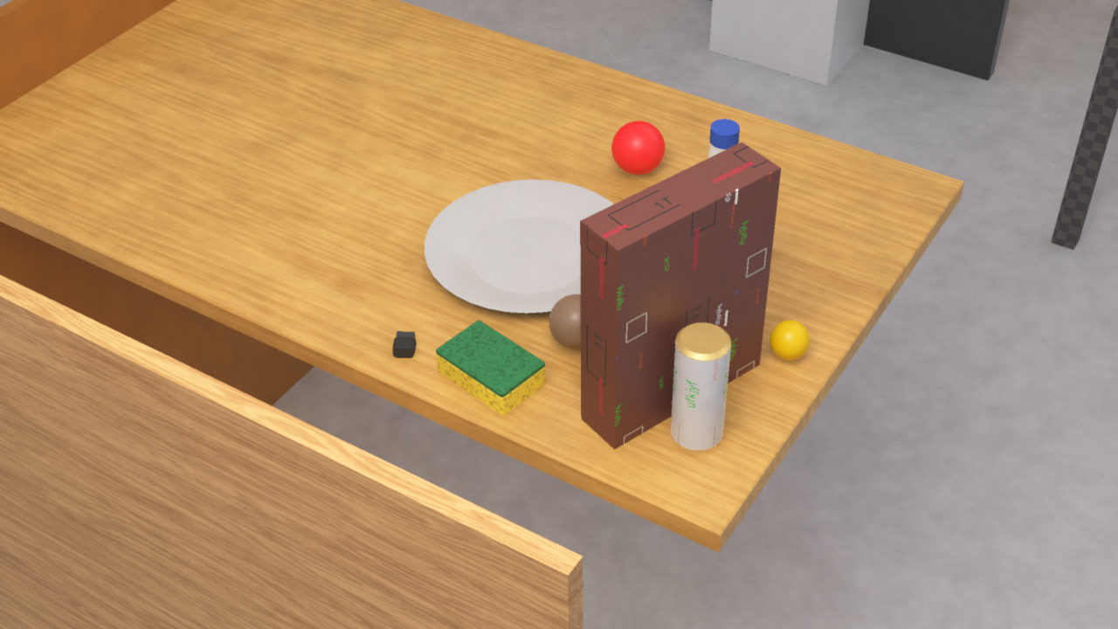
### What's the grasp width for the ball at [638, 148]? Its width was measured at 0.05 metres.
0.05 metres

